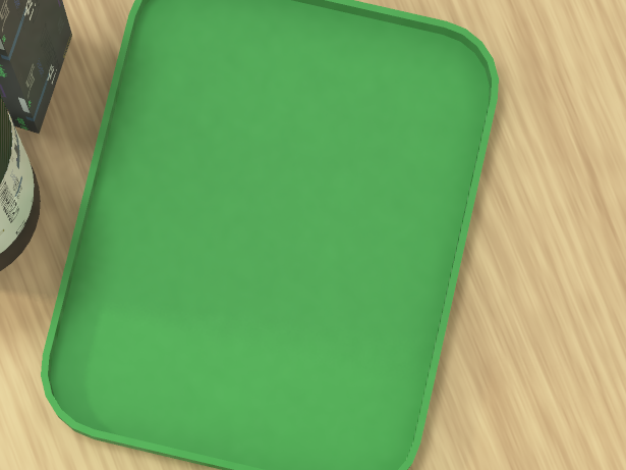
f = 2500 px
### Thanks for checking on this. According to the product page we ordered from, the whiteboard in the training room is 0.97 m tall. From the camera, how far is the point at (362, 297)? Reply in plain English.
The camera is 1.356 m from the point at (362, 297).

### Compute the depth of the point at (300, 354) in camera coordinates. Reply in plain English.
The depth is 1.35 m.

